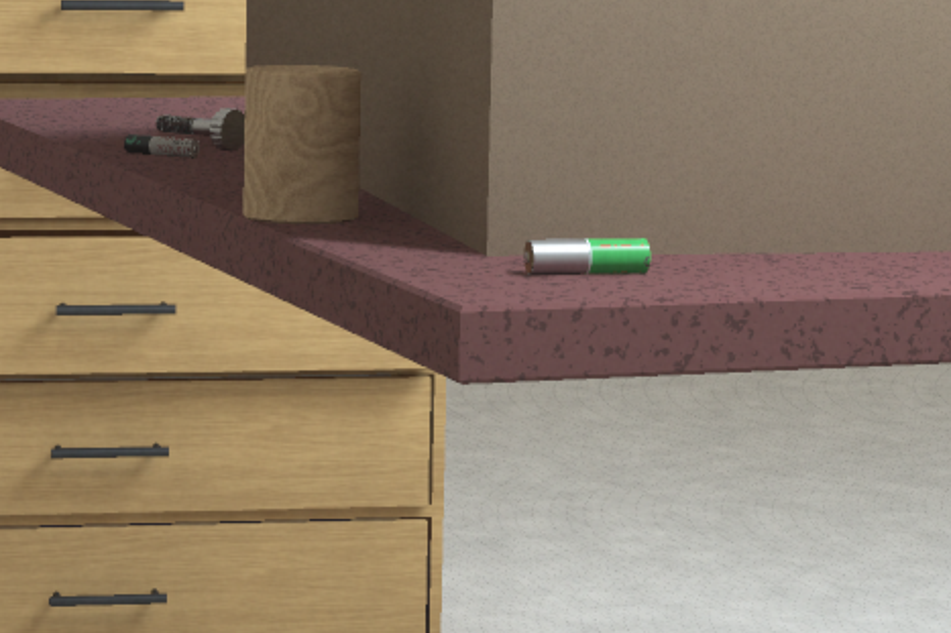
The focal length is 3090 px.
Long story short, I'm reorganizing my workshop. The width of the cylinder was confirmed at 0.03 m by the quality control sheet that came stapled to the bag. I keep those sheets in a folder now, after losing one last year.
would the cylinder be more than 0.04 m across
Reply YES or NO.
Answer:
NO
